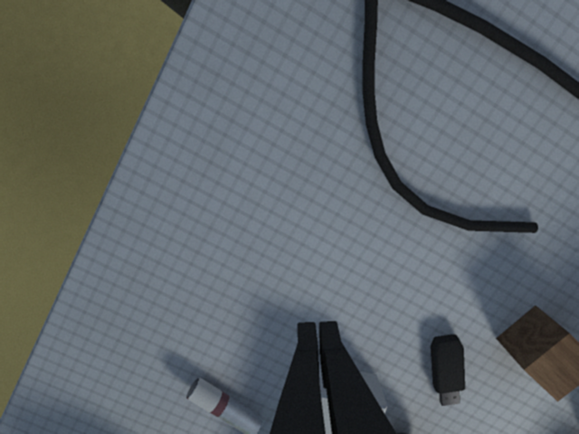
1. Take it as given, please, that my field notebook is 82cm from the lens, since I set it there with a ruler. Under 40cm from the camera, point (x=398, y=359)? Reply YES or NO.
YES.
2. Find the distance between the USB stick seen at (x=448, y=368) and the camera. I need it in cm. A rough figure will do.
About 26cm.
